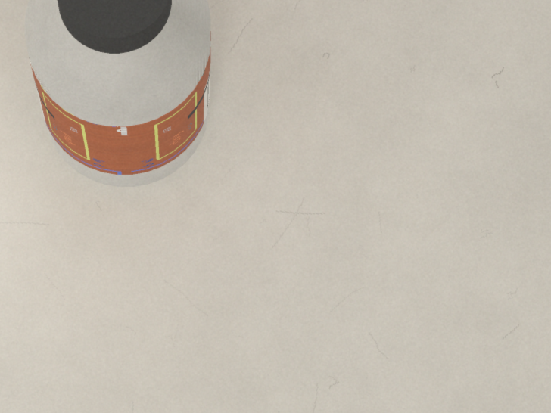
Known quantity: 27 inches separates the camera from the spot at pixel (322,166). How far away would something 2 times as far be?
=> 54 inches
